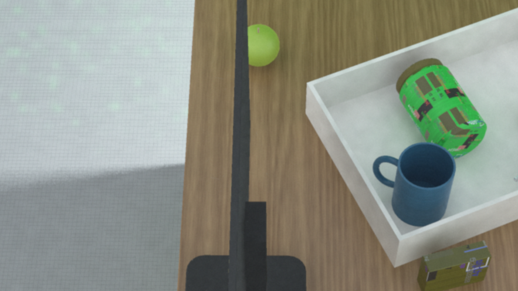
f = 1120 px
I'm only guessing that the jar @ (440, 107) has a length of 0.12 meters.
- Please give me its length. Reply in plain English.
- close to 0.15 meters
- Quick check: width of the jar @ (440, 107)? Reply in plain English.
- My estimate is 0.08 meters.
